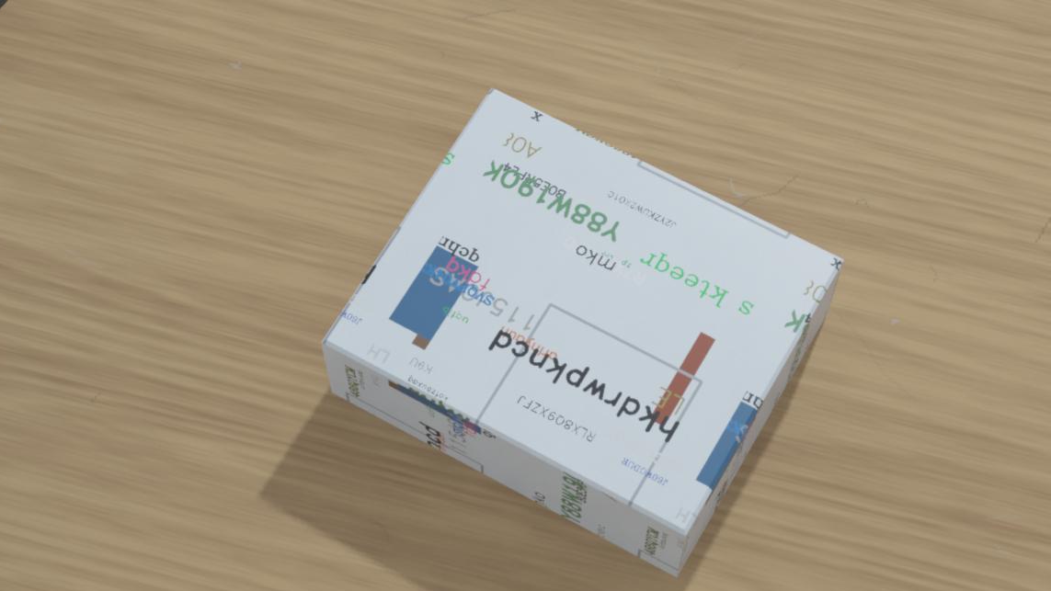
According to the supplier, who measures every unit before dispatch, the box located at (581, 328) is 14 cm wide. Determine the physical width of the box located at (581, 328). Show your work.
Physical size ≈ 14.0 cm (as stated)
So the width is 14.0 cm.
